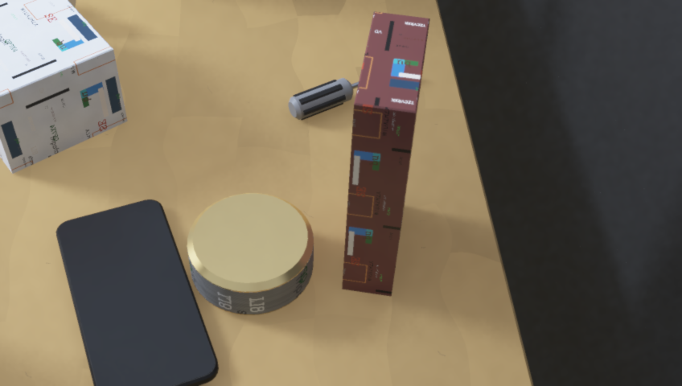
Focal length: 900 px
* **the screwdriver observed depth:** 72 centimetres
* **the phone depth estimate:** 59.6 centimetres
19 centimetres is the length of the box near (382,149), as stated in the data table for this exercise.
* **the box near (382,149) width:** 3.4 centimetres
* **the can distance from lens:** 59.2 centimetres
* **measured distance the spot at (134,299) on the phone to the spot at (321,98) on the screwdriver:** 22.7 centimetres
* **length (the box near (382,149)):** 19 centimetres
